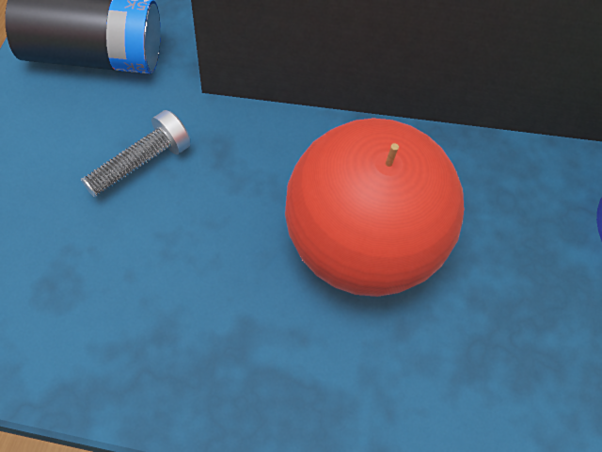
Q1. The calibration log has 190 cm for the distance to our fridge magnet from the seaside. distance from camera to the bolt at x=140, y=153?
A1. 26.1 cm

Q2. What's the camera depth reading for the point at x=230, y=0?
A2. 24.1 cm

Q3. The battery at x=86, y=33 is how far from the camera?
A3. 27 cm

